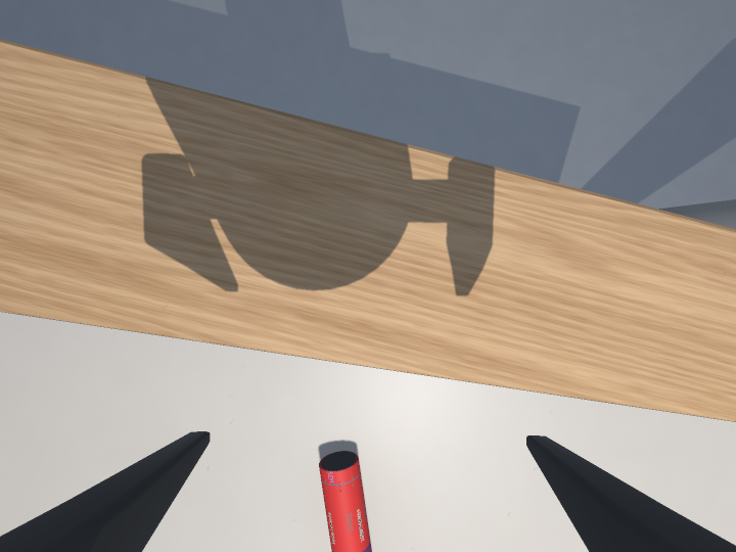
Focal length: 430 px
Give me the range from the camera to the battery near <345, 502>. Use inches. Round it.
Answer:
8 inches
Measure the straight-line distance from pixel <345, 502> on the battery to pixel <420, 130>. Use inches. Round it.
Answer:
40 inches
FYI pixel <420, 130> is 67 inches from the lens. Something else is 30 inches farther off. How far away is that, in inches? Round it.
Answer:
97 inches
